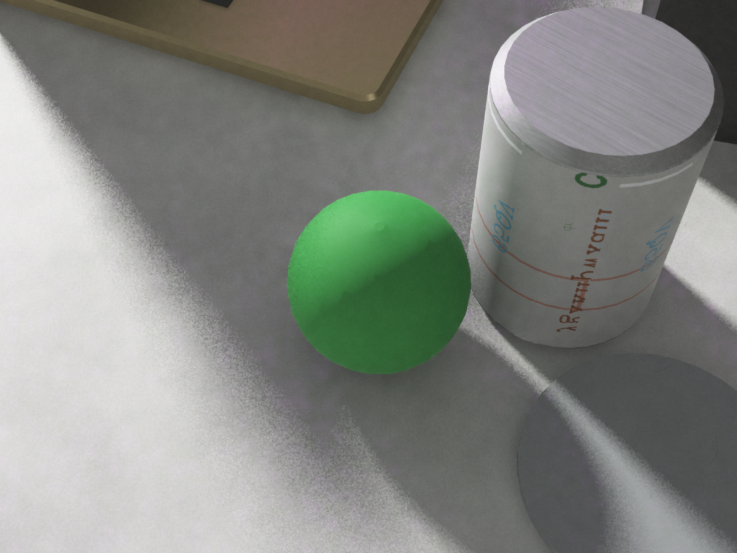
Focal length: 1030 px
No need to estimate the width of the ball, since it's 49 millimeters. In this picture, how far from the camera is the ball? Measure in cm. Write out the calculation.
Real size ≈ 4.9 cm (from the question)
Opposite edges: (287, 282), (470, 282)
Size in the image = 470 - 287 = 183 px
Distance = focal length · real size / size in the image = 1030 · 4.9 / 183 = 27.6 cm
